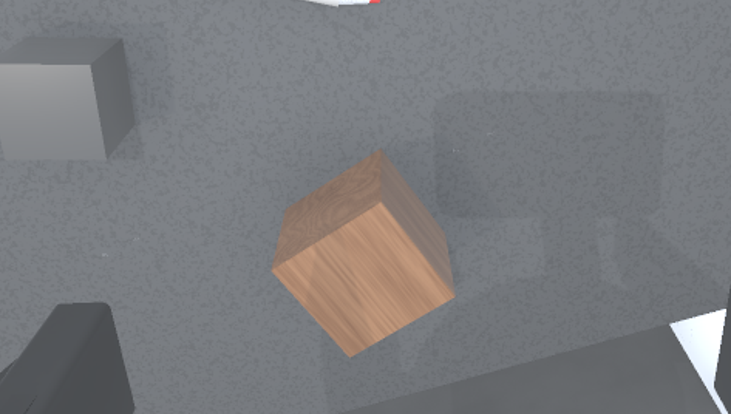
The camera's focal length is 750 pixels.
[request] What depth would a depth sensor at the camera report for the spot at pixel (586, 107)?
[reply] 28.6 cm
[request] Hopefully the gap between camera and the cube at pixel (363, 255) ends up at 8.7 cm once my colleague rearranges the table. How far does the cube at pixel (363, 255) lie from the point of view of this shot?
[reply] 26.3 cm
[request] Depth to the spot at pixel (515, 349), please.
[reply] 34.1 cm
